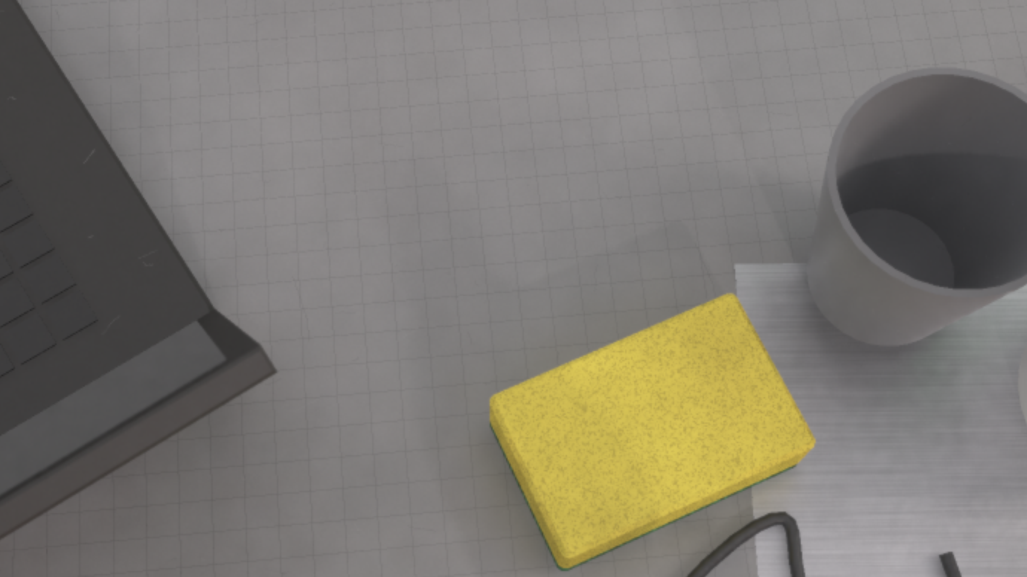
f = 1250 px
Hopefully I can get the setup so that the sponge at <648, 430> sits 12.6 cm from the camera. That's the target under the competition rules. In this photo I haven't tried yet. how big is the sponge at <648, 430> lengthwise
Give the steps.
Distance from the camera ≈ 48.1 cm
Edges: (519, 487), (777, 370)
Size in pixels = sqrt((777 - 519)^2 + (487 - 370)^2) = 283 px
Actual size = distance from the camera * size in pixels / focal length = 48.1 * 283 / 1250 = 10.9 cm
